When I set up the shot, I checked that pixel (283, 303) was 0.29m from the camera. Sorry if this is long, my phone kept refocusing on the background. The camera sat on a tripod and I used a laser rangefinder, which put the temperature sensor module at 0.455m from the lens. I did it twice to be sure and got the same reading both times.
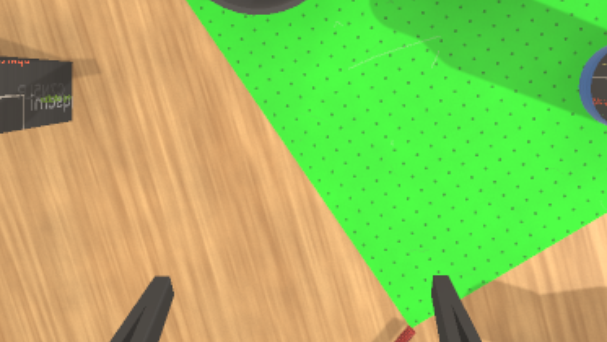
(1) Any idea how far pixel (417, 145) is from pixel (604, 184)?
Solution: 0.099m
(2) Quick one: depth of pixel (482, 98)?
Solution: 0.248m
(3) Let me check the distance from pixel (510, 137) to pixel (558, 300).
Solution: 0.093m
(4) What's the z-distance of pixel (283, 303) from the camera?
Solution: 0.29m
